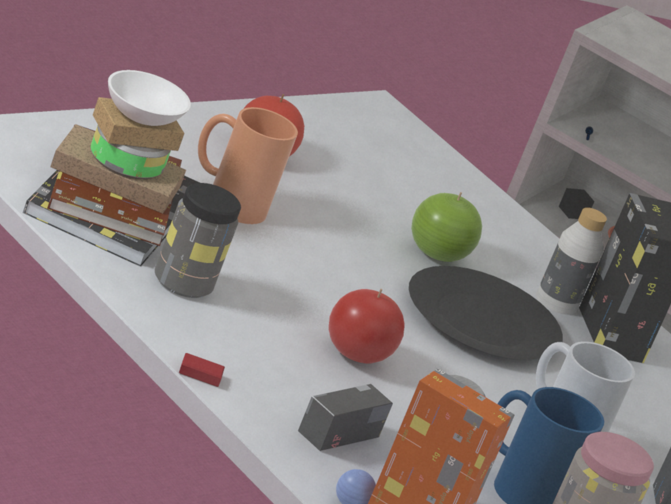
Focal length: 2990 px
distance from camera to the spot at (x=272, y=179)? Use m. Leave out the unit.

3.36

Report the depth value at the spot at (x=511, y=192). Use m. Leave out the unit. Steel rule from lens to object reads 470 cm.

4.7

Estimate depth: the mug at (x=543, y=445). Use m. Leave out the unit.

3.15

